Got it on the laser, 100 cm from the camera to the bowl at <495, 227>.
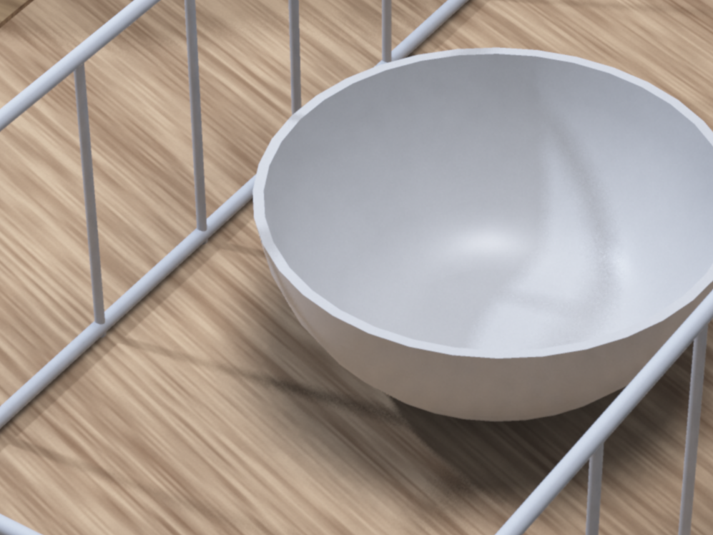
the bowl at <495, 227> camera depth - 100 cm
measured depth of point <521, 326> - 97.2 cm
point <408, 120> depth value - 99.3 cm
